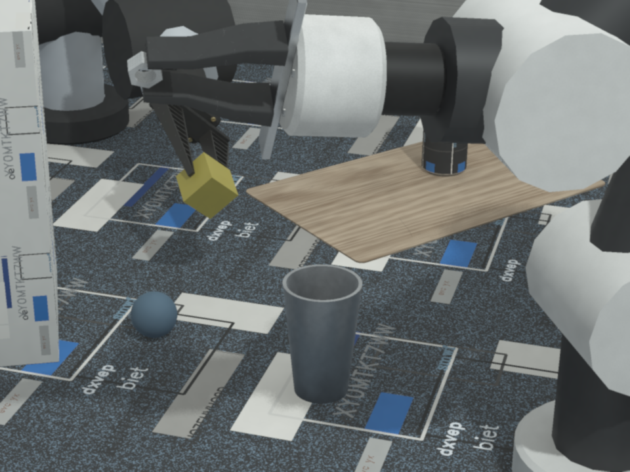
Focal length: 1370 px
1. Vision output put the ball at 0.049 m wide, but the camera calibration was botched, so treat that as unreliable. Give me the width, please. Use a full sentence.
The width across the ball works out to 0.042 m.
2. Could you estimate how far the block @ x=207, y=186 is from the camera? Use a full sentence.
The distance between the lens and the block @ x=207, y=186 is 1.286 m.
